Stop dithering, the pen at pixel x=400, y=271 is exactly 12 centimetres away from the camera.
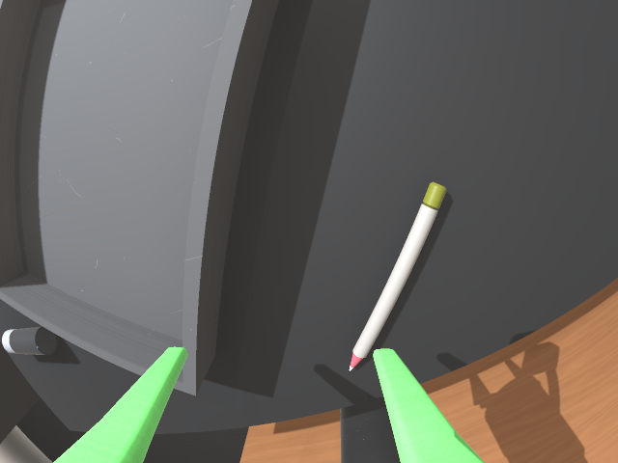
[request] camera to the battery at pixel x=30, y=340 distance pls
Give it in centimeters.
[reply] 14
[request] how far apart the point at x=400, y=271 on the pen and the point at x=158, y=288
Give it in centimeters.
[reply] 11.1
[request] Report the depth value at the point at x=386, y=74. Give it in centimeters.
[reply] 10.4
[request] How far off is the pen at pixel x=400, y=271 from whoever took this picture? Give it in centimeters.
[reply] 12
